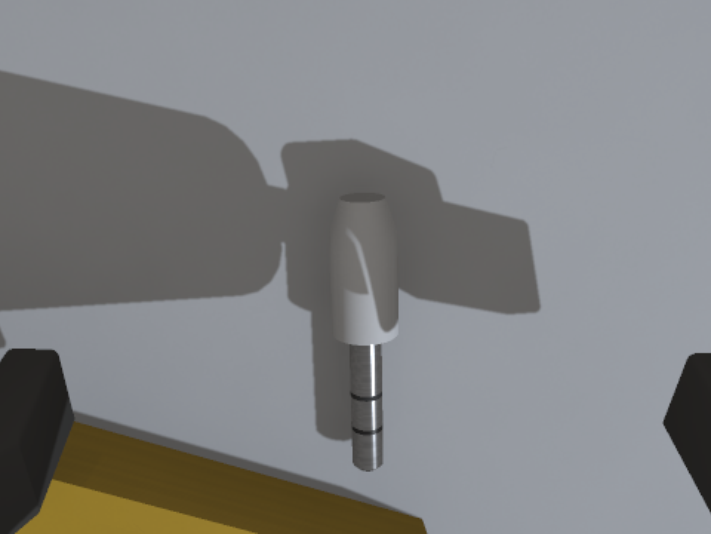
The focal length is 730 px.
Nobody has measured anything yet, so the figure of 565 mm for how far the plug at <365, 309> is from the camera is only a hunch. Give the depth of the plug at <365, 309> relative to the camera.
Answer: 135 mm.
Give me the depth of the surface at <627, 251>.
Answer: 153 mm.
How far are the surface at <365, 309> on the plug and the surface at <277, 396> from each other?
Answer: 32 mm.
